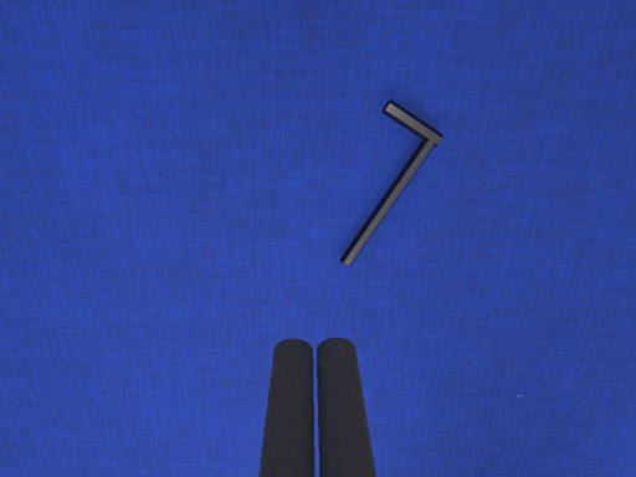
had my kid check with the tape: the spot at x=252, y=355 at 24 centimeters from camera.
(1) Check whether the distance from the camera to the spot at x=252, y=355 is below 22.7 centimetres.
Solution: Nope.
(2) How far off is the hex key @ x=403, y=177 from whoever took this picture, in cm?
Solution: Depth: 19.3 centimetres.
